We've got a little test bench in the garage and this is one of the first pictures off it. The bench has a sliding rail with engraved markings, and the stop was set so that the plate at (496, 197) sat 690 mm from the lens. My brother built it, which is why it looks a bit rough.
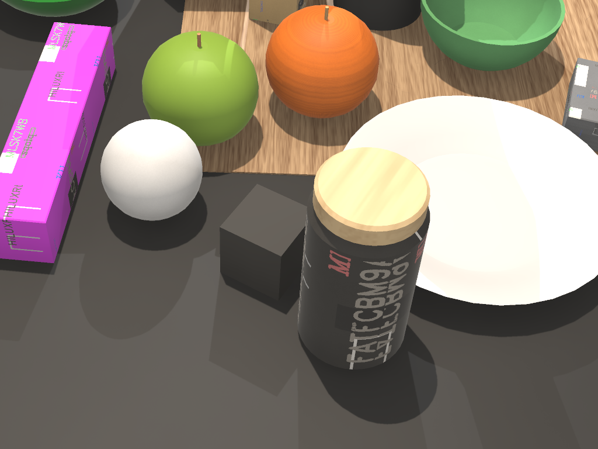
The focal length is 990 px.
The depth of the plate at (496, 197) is 690 mm.
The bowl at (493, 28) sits 820 mm from the camera.
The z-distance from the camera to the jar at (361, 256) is 511 mm.
